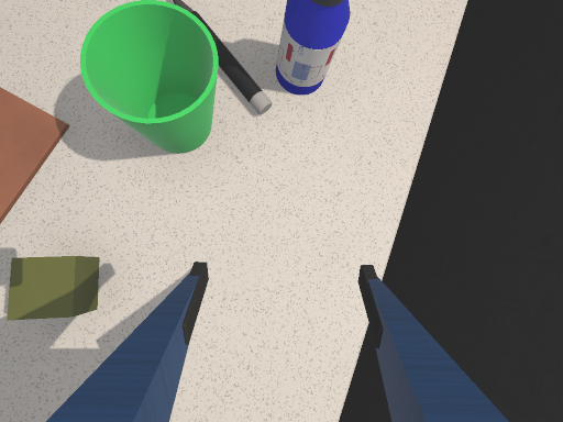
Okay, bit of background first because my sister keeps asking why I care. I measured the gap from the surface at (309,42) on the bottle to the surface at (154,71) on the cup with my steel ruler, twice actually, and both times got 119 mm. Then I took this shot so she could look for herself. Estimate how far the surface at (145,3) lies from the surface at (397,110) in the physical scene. 220 mm
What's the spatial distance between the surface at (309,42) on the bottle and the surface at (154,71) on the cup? 119 mm
